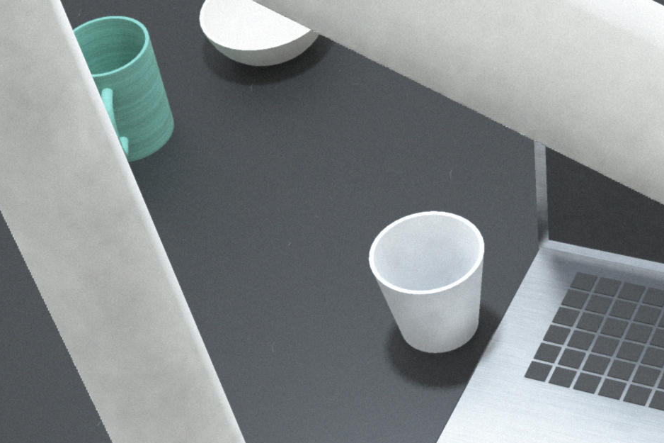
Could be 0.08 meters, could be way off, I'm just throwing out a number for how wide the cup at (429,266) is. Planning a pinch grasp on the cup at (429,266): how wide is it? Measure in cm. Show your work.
Distance from the camera ≈ 145.2 cm
Edges: (375, 277), (480, 285)
Apparent size = √((480 - 375)² + (285 - 277)²) = 105 px
Focal length ≈ 1960 px
Real size = distance from the camera × apparent size / focal length = 145.2 × 105 / 1960 = 7.8 cm
